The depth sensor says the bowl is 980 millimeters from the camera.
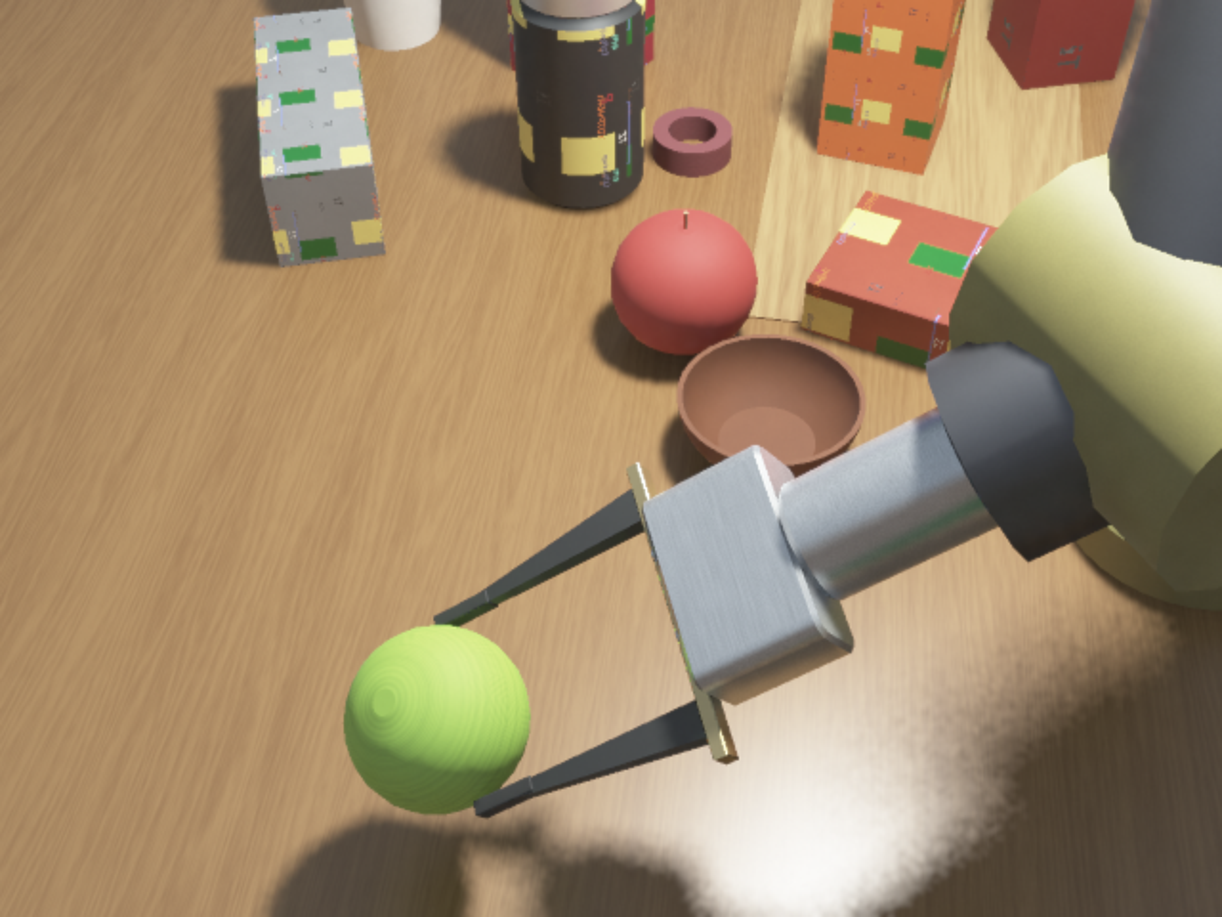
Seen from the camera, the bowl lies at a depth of 980 millimeters.
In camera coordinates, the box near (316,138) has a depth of 1062 millimeters.
